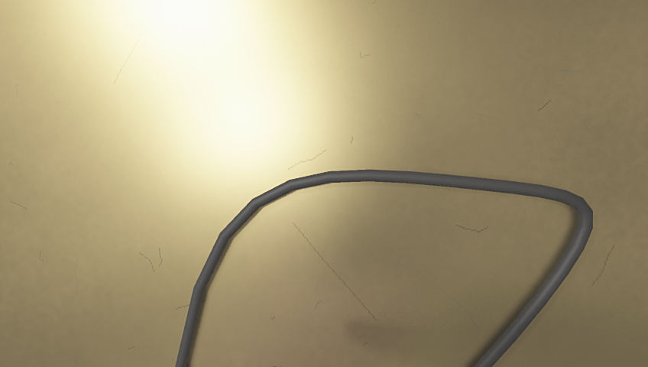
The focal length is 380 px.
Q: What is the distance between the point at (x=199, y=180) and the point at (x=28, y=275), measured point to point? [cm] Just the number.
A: 10.6
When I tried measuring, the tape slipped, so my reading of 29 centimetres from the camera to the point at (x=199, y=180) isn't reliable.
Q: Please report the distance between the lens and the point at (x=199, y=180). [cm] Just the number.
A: 17.1
